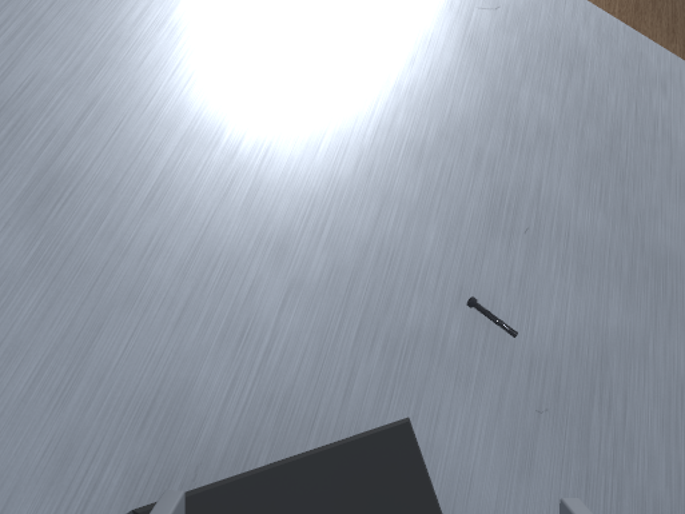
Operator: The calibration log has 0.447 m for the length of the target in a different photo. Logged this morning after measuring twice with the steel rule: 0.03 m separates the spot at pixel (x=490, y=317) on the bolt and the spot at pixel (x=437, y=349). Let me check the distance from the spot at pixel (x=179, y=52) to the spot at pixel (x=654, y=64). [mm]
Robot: 305 millimetres
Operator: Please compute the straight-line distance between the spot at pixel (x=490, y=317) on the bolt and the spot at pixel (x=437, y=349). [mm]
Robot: 30 millimetres
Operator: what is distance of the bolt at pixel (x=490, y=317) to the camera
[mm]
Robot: 255 millimetres
